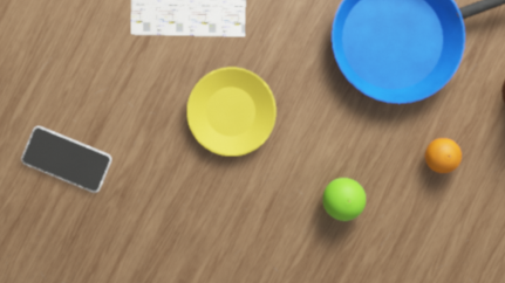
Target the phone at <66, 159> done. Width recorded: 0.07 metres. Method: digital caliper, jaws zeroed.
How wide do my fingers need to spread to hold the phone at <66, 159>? 0.07 metres.
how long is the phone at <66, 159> 0.14 metres.
